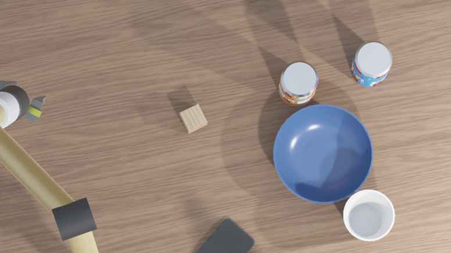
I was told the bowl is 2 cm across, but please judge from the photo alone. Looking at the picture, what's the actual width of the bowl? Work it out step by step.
Depth: about 499.3 cm
Edge pixels: (273, 154), (373, 154)
Size in pixels = 373 - 273 = 100 px
Focal length: about 2790 px
Physical size = depth * size in pixels / focal length = 499.3 * 100 / 2790 = 17.9 cm
